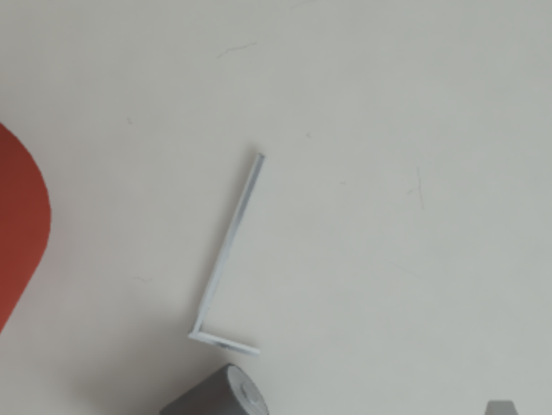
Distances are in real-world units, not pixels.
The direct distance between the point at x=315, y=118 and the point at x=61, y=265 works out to 10 cm.
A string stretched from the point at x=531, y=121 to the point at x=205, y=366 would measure 14.2 cm.
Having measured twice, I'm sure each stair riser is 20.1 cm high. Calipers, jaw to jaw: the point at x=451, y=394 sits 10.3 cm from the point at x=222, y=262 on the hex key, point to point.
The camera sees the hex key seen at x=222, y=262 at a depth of 25.9 cm.
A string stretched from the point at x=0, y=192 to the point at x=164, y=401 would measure 10.9 cm.
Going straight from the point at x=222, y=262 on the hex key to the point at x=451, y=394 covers 10.3 cm.
